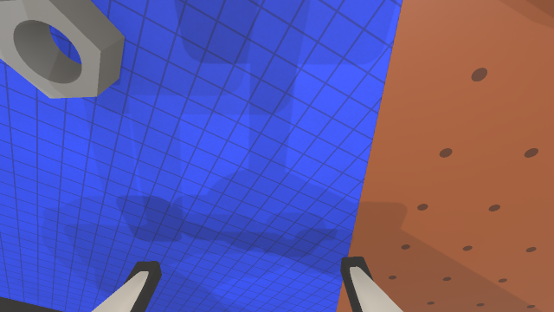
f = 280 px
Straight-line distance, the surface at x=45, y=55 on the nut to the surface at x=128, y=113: 1 inch.
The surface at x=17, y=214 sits 6 inches from the camera.
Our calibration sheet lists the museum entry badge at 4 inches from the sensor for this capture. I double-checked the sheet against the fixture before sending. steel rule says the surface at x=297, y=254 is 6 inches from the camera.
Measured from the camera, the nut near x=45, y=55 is 3 inches away.
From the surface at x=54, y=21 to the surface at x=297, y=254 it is 5 inches.
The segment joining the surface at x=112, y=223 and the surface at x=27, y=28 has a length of 4 inches.
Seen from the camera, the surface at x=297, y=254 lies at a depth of 6 inches.
